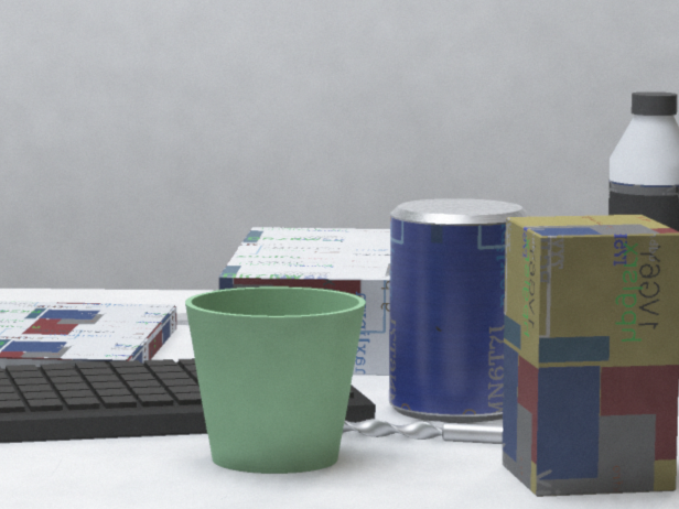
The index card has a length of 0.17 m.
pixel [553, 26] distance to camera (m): 2.2
